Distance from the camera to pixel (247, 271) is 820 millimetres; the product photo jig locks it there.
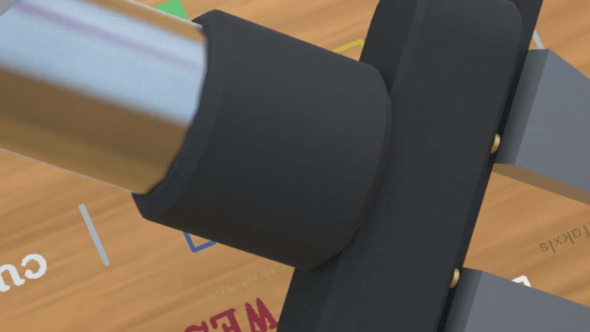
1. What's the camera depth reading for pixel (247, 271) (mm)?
That's 820 millimetres.
